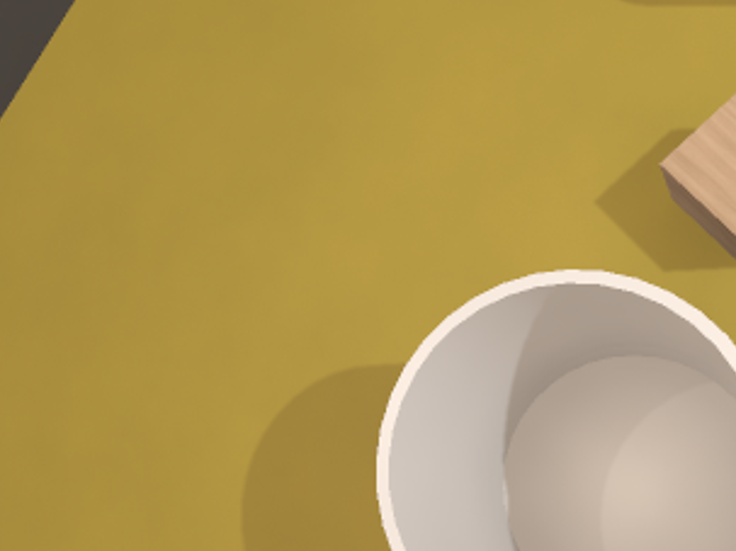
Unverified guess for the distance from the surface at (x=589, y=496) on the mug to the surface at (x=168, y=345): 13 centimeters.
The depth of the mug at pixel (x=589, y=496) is 28 centimeters.
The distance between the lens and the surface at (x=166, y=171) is 38 centimeters.
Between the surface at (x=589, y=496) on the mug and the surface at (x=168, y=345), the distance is 17 centimeters.
